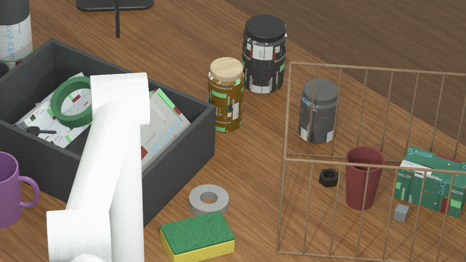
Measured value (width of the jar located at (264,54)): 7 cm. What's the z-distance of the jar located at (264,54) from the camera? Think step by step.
Real size ≈ 7.0 cm (as stated)
Endpoints: (242, 52), (285, 55)
Size in pixels = √((285 − 242)² + (55 − 52)²) = 43 px
Focal length ≈ 1260 px
Distance from the camera = focal length × real size ÷ size in pixels = 1260 × 7.0 ÷ 43 = 205.1 cm
